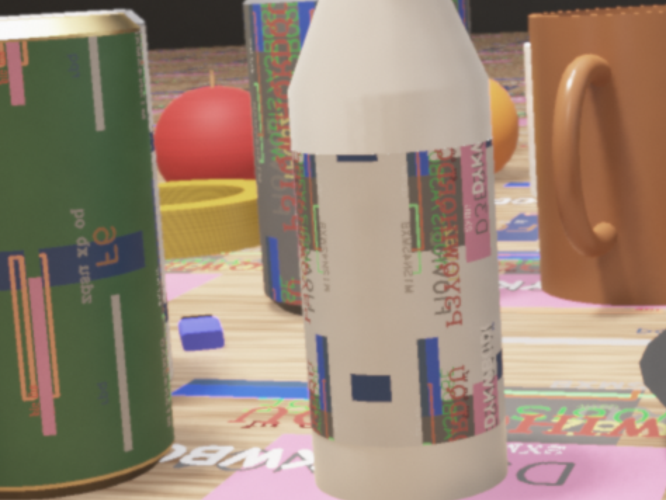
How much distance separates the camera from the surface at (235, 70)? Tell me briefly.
Measured from the camera, the surface at (235, 70) is 96.6 inches away.
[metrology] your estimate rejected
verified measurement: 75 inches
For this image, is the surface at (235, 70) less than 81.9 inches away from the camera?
yes
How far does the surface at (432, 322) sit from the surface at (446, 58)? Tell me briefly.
Going straight from the surface at (446, 58) to the surface at (432, 322) covers 1.9 inches.
